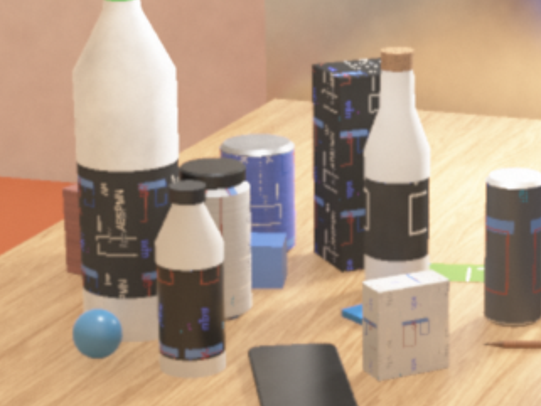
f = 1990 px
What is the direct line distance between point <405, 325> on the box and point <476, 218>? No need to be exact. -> 0.5m.
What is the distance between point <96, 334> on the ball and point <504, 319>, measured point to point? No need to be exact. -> 0.4m.
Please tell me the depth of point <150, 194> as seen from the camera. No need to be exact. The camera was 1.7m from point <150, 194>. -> 1.7m.
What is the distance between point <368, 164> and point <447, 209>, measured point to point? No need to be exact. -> 0.3m.
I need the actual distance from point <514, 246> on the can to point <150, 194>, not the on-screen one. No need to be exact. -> 0.3m.
